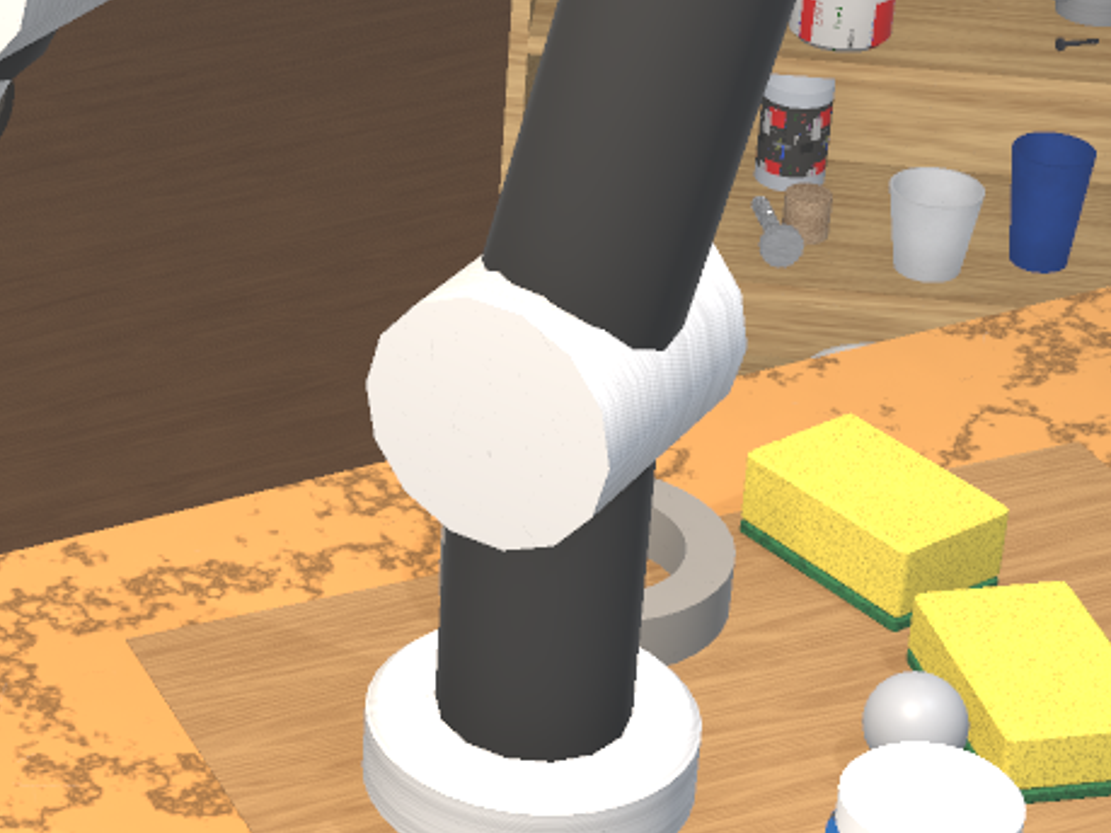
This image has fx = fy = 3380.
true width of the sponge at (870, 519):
0.07 meters
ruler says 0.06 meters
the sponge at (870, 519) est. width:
0.06 meters
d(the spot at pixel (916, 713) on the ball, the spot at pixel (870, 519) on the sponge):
0.11 meters
